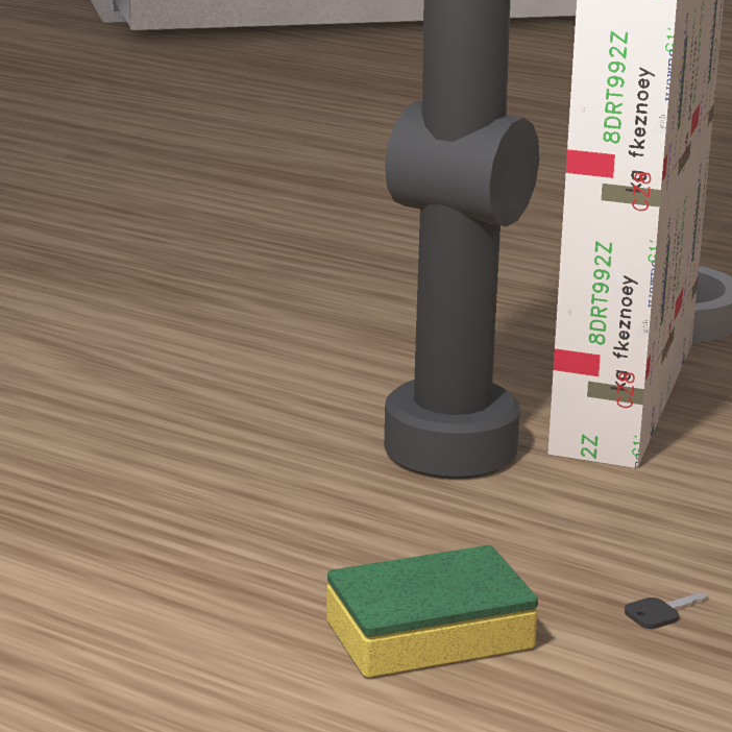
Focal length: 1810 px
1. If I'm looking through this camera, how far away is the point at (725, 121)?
Approx. 181.2 cm.
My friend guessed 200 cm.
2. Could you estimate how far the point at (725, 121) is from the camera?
Approx. 181.2 cm.
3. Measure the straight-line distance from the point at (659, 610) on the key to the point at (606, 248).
Approx. 22 cm.
